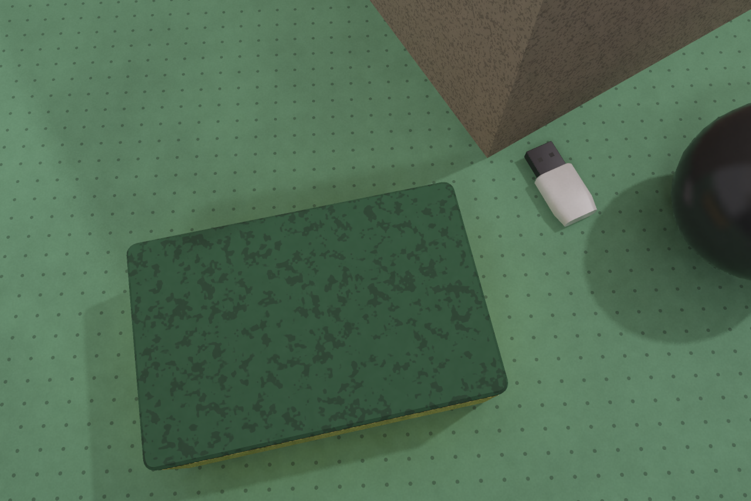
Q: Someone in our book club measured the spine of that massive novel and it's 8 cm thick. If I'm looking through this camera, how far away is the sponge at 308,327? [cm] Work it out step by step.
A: True span ≈ 7.5 cm
Endpoints: (284, 213), (328, 436)
Span in pixels = √((328 - 284)² + (436 - 213)²) = 227 px
Focal length ≈ 600 px
Distance from the camera = focal length × true span / span in pixels = 600 × 7.5 / 227 = 19.8 cm
